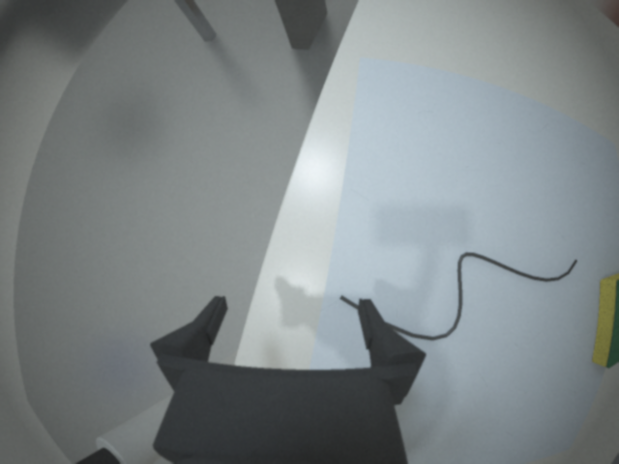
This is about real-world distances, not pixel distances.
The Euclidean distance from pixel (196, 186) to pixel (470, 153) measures 1.333 metres.
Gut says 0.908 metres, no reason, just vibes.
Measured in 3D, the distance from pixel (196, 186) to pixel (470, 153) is 1.333 metres.
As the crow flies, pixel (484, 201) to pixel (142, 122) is 2.01 metres.
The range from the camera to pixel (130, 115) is 1.487 metres.
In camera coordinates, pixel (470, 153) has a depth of 0.181 metres.
